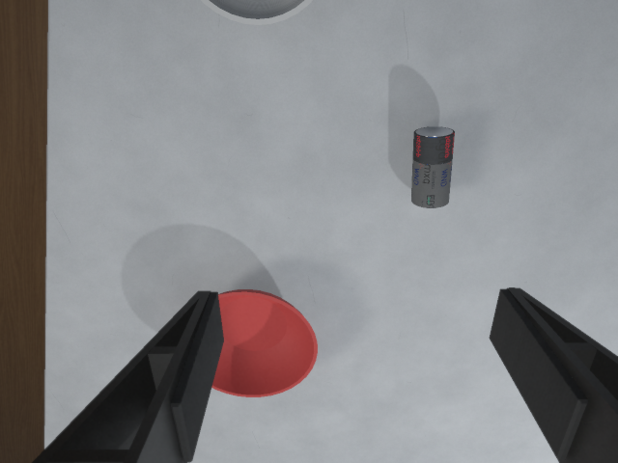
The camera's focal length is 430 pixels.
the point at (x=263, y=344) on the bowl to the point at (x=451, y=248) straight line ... 18.2 cm
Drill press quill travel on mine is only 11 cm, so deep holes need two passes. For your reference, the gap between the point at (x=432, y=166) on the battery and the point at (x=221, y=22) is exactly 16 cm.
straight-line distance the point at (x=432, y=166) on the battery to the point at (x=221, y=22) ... 16 cm
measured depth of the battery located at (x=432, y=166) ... 27.9 cm
